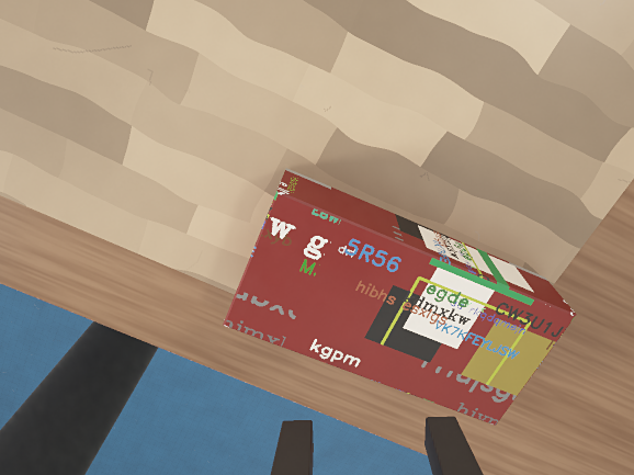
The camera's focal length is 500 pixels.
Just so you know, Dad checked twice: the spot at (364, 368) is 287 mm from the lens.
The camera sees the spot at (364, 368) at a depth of 287 mm.
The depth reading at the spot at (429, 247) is 269 mm.
